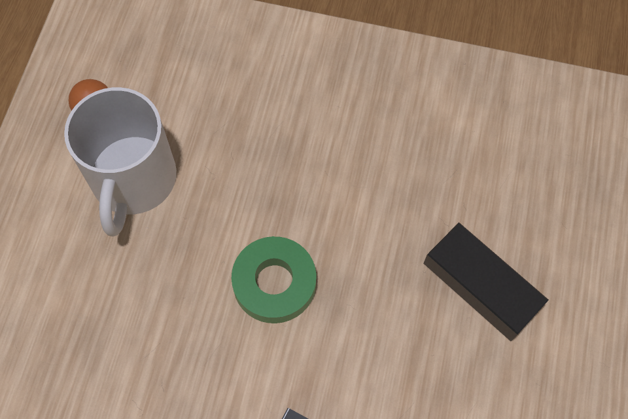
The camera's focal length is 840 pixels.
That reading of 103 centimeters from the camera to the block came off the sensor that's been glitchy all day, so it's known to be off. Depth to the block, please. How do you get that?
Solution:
True size ~ 9.8 cm
Opposite edges: (440, 241), (529, 320)
Size in pixels = sqrt((529 - 440)**2 + (320 - 241)**2) = 119 px
Distance from the camera = focal length * true size / size in pixels = 840 * 9.8 / 119 = 69.2 cm
